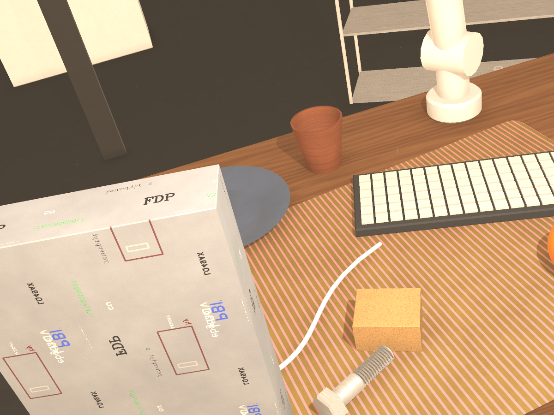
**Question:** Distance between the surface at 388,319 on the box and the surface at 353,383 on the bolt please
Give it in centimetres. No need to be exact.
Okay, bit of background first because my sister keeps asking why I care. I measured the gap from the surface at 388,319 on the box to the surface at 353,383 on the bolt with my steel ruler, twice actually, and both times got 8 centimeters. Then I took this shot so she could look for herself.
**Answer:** 8 centimeters.

